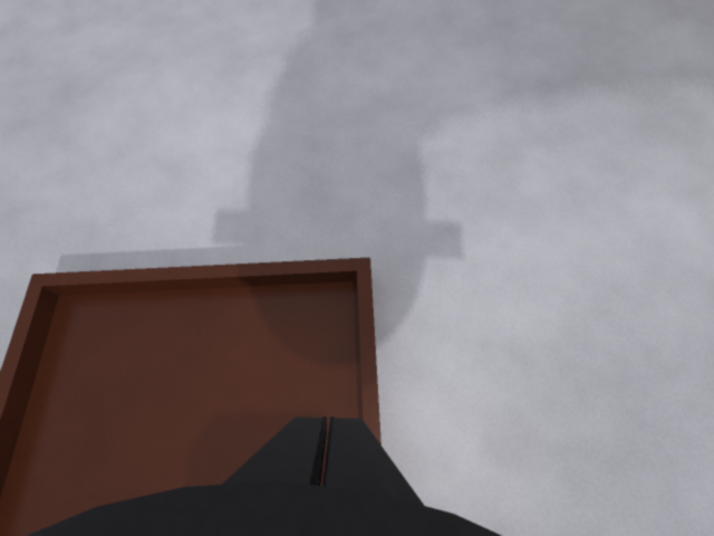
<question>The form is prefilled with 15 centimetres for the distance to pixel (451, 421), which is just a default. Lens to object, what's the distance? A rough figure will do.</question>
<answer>14 centimetres</answer>
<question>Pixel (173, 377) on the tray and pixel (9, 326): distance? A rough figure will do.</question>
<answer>7 centimetres</answer>
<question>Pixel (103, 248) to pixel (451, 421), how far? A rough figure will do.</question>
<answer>15 centimetres</answer>
